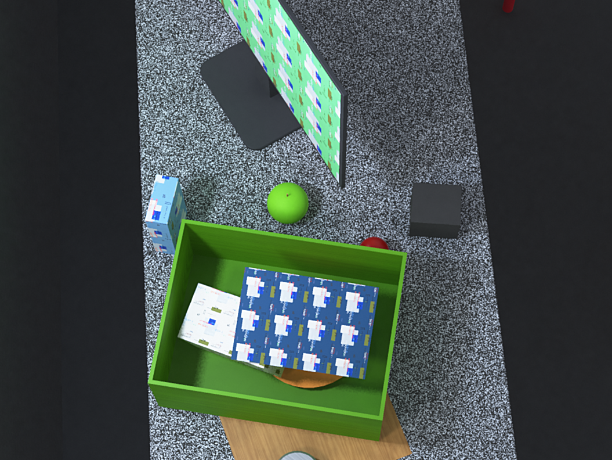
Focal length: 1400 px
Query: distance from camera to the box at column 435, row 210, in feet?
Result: 8.4 ft
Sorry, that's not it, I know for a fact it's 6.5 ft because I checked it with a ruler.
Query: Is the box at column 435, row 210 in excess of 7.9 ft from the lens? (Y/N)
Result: N
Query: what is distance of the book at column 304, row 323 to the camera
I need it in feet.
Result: 6.1 ft
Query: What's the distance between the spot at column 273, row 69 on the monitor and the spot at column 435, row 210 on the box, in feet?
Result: 1 ft
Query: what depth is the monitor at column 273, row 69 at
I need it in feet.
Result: 6.4 ft
